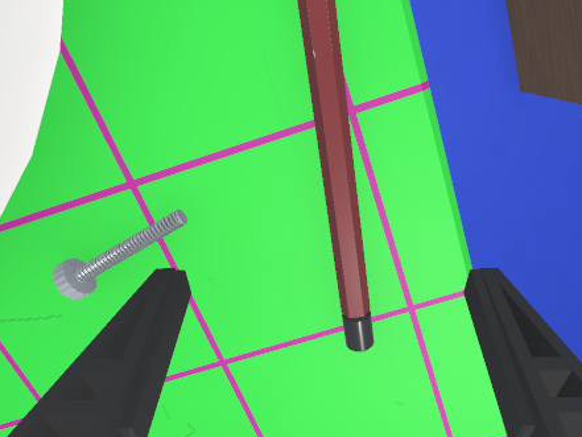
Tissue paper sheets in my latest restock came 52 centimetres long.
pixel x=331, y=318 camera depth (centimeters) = 12
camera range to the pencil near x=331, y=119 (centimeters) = 9
